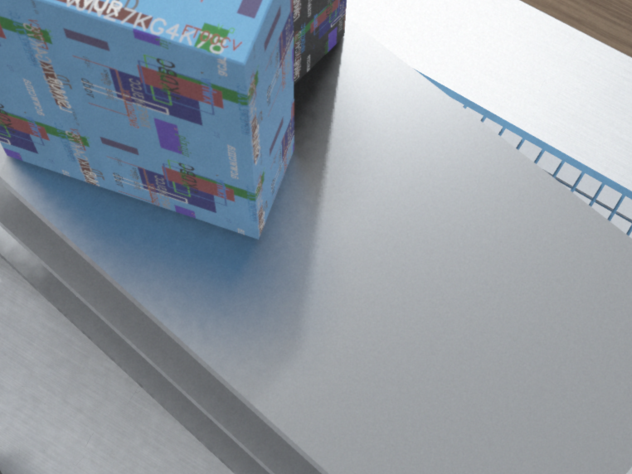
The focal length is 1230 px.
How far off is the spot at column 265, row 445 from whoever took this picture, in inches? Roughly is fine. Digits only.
31
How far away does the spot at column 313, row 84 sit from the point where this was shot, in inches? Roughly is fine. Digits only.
28
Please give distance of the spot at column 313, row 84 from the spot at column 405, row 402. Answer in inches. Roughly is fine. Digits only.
8
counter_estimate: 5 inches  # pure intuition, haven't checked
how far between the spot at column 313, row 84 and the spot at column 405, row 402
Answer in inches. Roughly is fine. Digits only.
8
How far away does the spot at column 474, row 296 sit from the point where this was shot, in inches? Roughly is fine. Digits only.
26
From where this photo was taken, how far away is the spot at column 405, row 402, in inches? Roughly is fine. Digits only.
25
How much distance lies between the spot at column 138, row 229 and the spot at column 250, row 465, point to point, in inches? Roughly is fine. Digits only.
12
